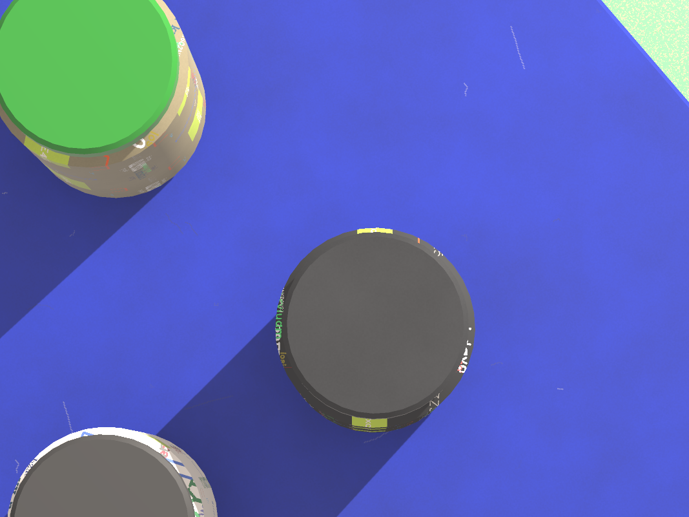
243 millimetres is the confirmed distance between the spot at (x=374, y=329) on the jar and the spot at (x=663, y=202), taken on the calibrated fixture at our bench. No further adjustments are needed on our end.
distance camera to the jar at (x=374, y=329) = 1286 millimetres.
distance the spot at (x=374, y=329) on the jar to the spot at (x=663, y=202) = 243 millimetres.
